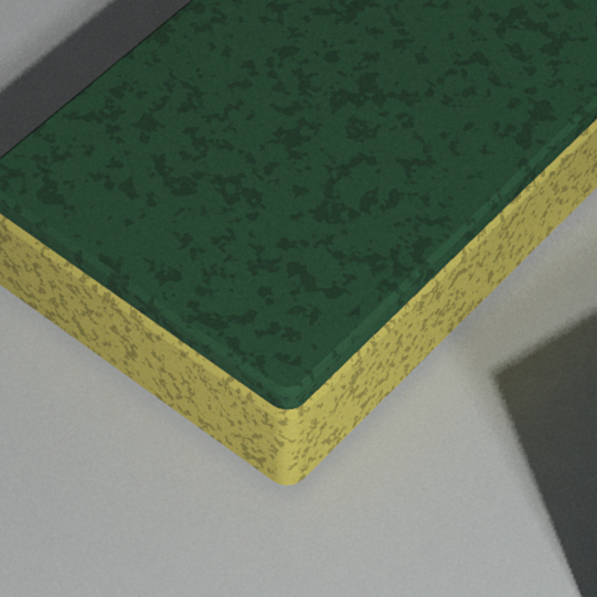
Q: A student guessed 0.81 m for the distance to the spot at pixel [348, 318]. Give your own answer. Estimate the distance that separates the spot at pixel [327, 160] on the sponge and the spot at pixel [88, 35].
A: As the crow flies, the spot at pixel [327, 160] on the sponge to the spot at pixel [88, 35] is 0.079 m.
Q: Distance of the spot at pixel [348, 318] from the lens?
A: The z-distance from the camera to the spot at pixel [348, 318] is 0.401 m.
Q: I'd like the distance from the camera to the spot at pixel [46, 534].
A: The scene depth at the spot at pixel [46, 534] is 0.41 m.
